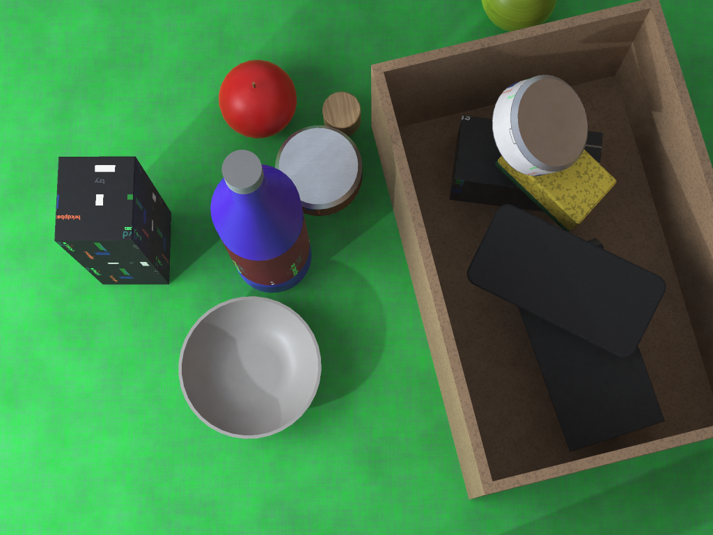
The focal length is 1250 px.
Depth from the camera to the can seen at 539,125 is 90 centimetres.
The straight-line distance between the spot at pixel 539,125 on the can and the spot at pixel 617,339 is 16 centimetres.
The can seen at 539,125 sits 90 centimetres from the camera.
